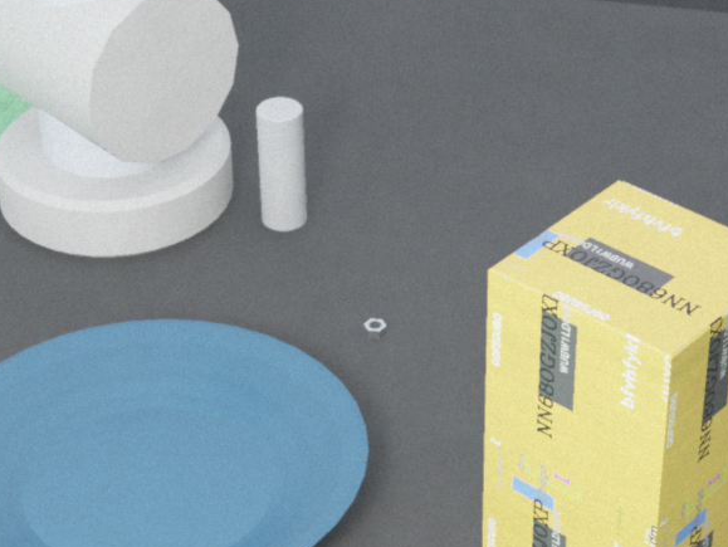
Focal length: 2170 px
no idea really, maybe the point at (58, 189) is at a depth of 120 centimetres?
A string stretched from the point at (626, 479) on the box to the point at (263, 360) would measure 31.9 centimetres.
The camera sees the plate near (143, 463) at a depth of 98.8 centimetres.
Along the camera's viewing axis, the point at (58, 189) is 111.9 centimetres out.
